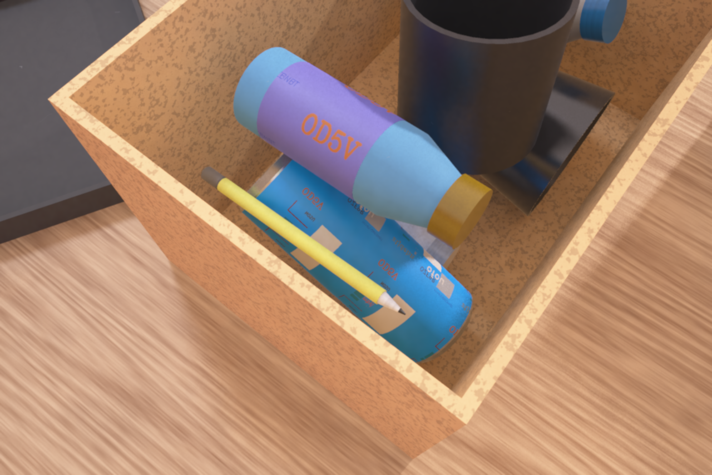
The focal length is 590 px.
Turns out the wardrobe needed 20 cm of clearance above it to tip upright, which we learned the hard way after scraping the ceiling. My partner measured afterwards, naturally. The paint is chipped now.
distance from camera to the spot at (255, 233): 39.4 cm.
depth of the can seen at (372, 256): 29.8 cm.
